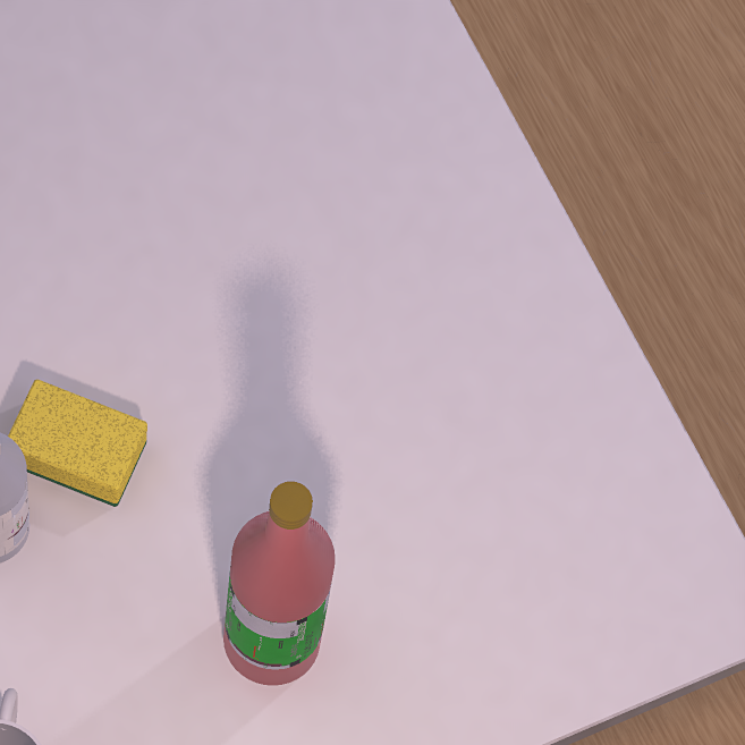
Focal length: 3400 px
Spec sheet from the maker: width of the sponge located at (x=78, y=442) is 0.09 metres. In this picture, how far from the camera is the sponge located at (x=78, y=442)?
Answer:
3.36 metres.
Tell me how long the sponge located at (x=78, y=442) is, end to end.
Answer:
0.13 metres.
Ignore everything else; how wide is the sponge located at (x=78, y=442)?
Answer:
The answer is 0.09 metres.
